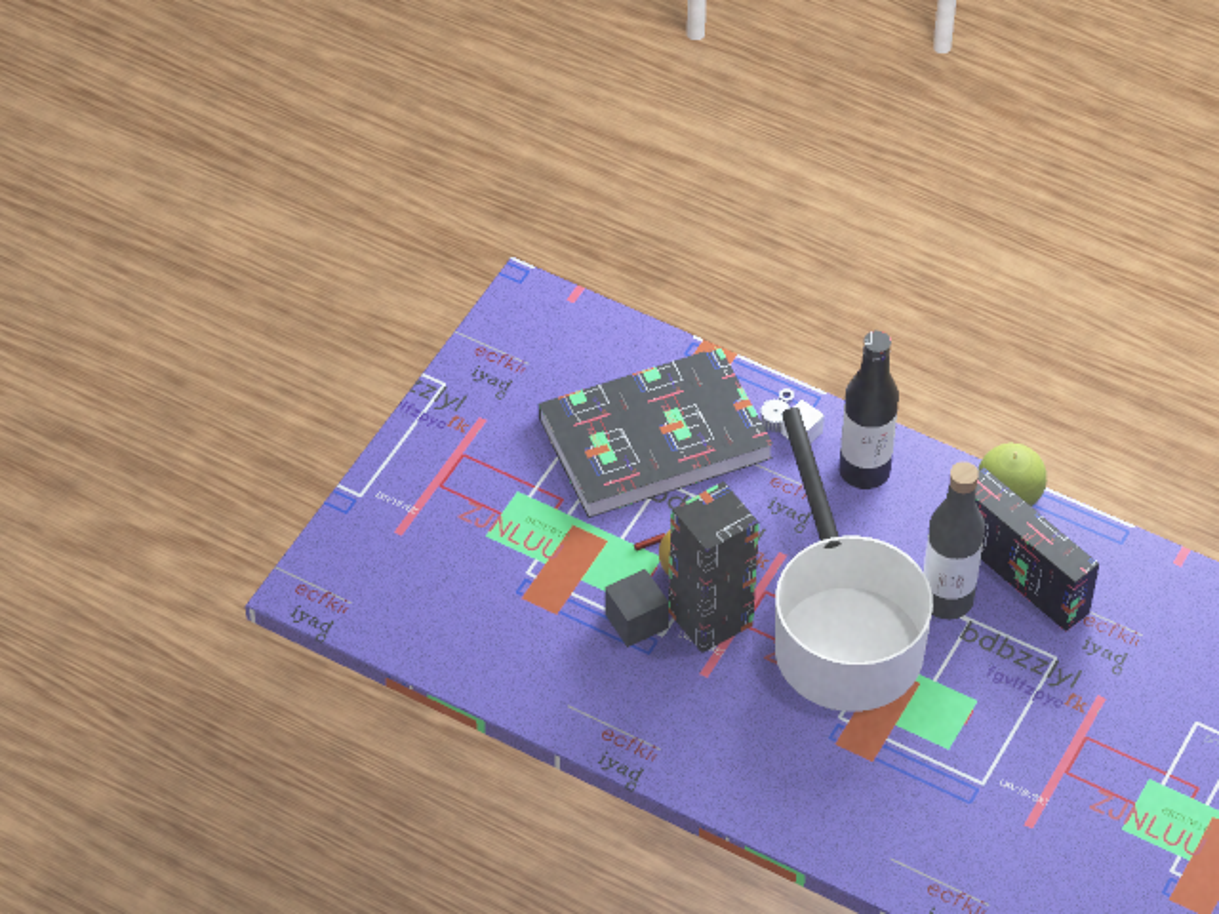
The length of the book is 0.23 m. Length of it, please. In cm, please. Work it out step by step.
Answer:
True size ≈ 23.0 cm, as given
Answer: 23.0 cm
